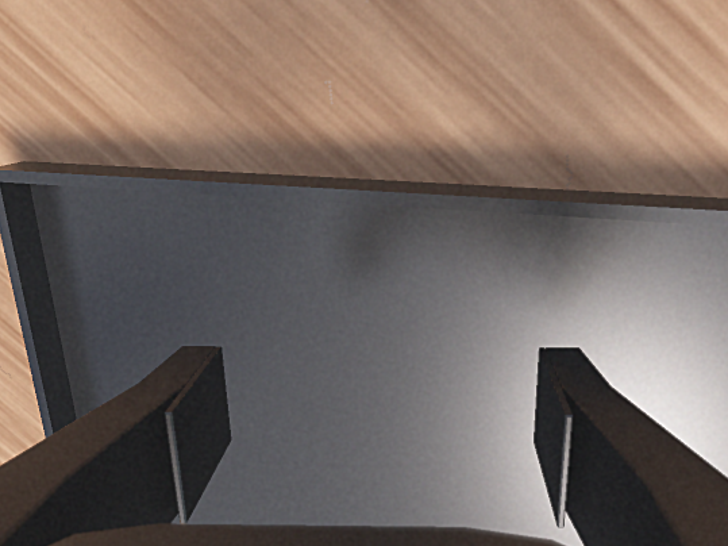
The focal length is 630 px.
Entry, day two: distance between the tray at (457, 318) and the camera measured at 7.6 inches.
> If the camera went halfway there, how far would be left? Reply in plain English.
Going by the figure you gave, it's 3.8 inches.
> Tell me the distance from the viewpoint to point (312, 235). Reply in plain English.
Measured from the camera, point (312, 235) is 7.8 inches away.
